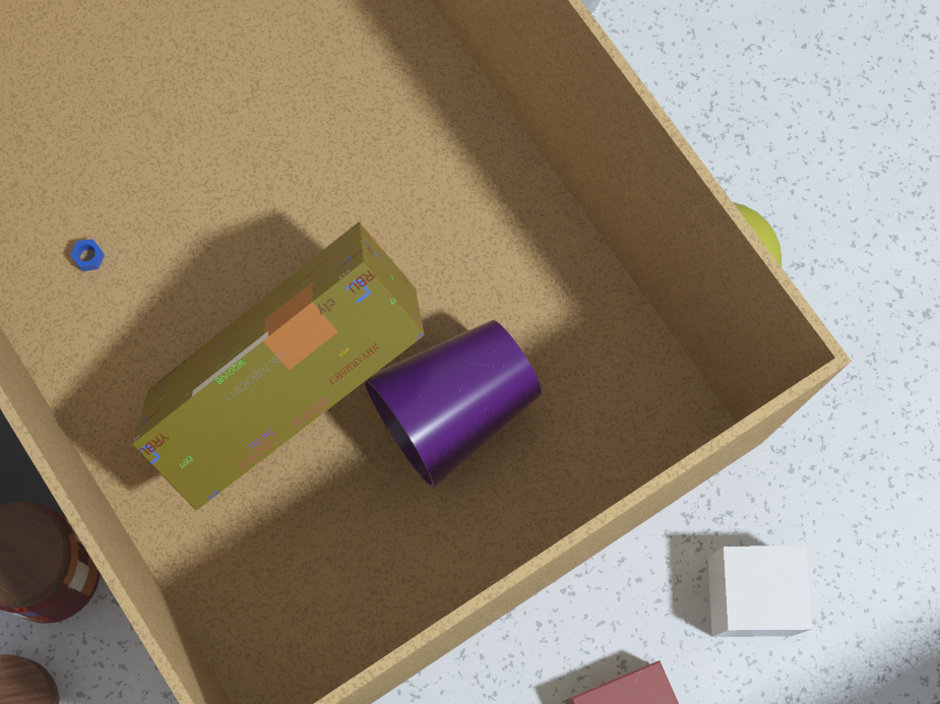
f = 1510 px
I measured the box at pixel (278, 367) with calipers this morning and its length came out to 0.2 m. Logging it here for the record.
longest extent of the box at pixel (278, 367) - 0.2 m
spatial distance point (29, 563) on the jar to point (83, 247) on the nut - 0.254 m
